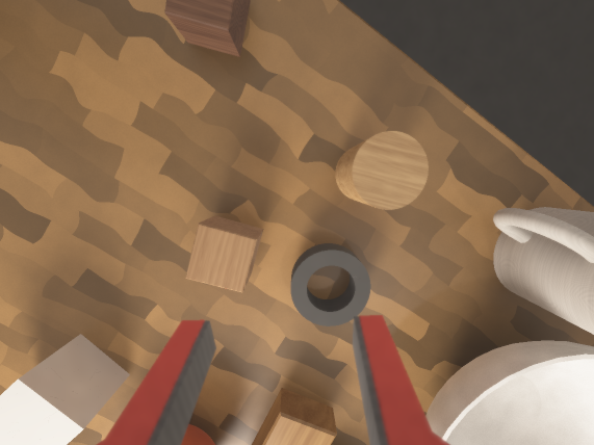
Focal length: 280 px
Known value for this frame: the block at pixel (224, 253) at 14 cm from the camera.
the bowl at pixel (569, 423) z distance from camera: 18 cm
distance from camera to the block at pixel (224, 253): 14 cm
